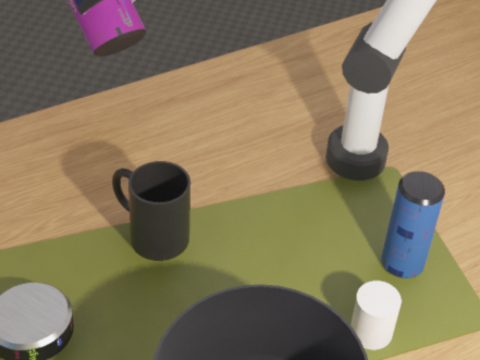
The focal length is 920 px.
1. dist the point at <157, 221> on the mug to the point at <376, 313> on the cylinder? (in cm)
26 centimetres
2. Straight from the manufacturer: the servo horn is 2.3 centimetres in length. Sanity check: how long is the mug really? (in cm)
11 centimetres
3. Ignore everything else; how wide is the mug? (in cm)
7 centimetres
